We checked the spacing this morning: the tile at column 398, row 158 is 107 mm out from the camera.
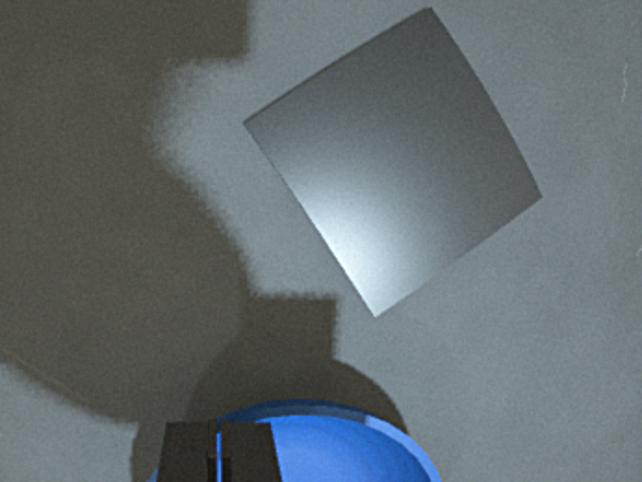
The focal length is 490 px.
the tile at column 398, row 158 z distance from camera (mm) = 107
